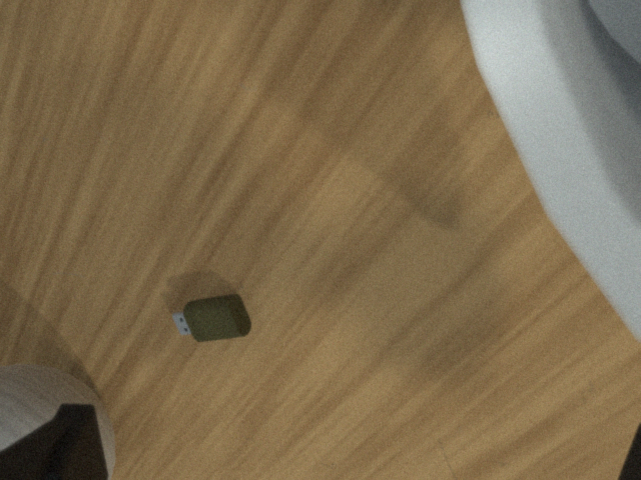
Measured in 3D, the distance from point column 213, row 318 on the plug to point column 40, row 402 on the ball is 6.6 cm.
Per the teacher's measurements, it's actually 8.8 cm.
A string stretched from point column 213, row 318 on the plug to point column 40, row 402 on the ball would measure 8.8 cm.
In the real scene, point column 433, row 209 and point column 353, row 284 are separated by 4.4 cm, point to point.
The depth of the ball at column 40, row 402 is 26.2 cm.
